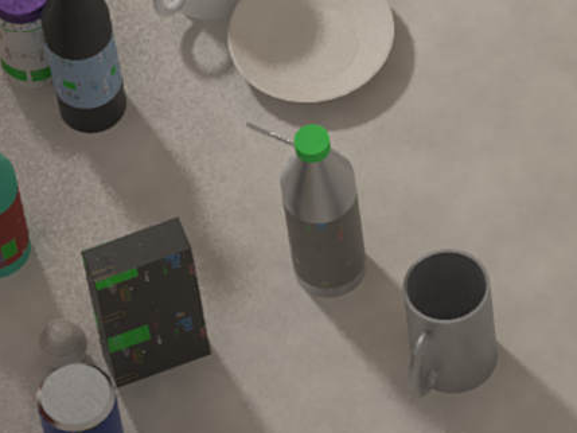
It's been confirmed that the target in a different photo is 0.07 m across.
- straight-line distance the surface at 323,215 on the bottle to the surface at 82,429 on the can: 0.28 m.
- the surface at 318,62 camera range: 5.17 m.
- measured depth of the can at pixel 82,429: 4.85 m.
